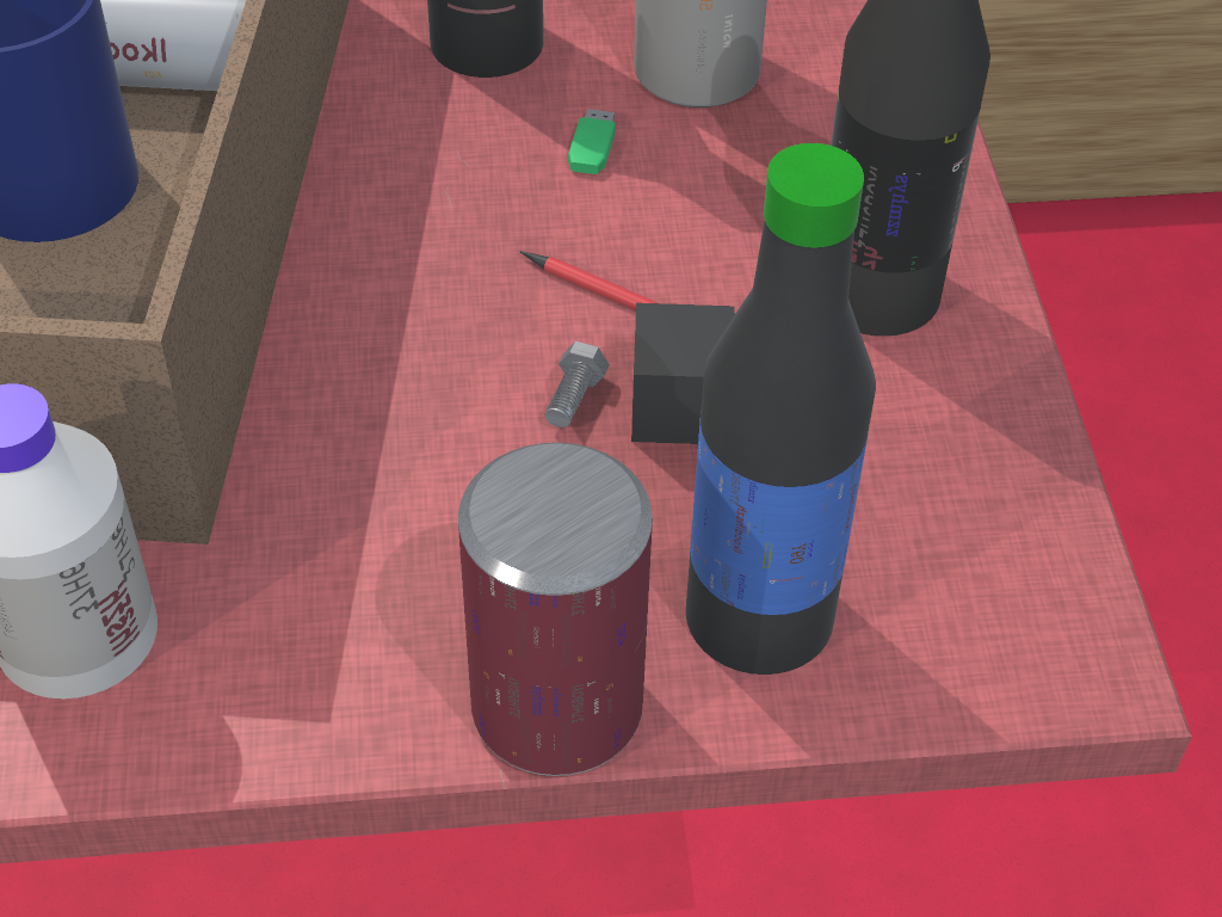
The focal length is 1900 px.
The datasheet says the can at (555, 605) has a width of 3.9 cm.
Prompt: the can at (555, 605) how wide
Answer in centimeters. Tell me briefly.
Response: No need to estimate: it's 3.9cm.

